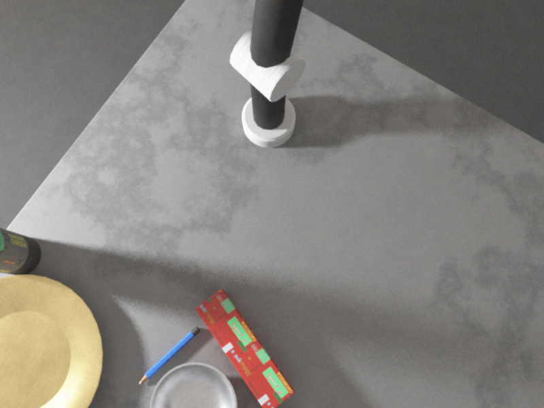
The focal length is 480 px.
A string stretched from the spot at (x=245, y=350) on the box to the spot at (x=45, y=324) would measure 301 mm.
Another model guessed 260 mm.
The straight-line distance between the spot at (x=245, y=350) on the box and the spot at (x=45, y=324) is 301 mm.
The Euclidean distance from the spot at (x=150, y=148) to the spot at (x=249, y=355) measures 359 mm.
